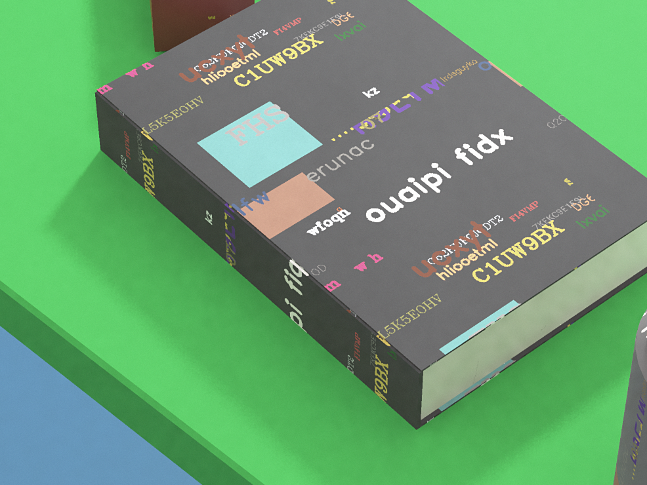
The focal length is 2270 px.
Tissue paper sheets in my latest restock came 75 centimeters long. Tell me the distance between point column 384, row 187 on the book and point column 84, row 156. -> ~14.2 centimeters
